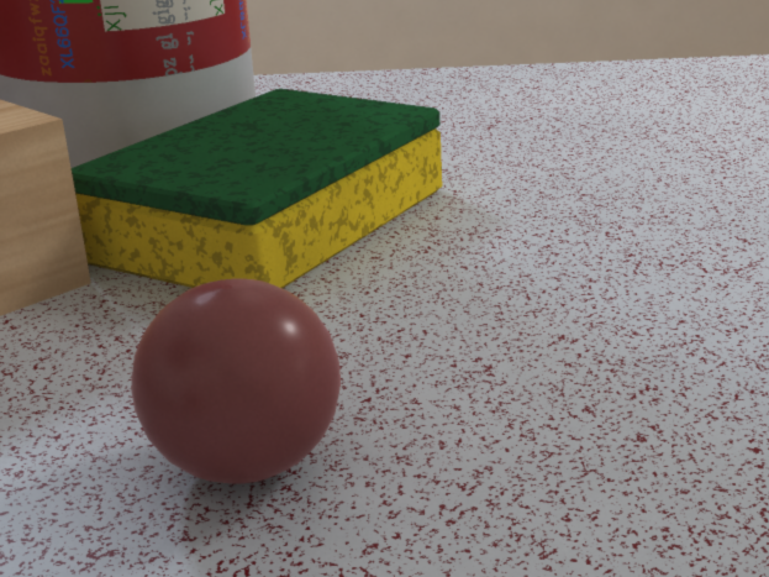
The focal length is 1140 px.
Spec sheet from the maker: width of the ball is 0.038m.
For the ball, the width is 0.038m.
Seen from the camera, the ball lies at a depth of 0.202m.
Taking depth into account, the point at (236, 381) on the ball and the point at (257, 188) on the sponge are 0.107m apart.
